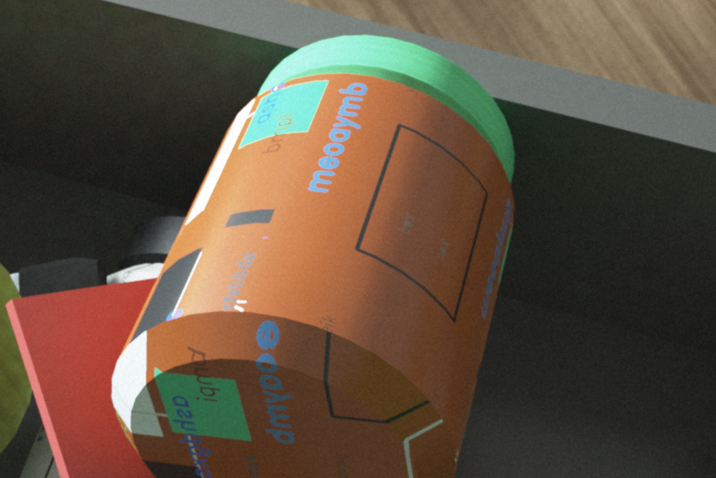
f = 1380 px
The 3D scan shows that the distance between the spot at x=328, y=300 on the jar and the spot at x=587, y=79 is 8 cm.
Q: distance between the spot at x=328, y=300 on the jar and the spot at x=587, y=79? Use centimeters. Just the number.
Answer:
8
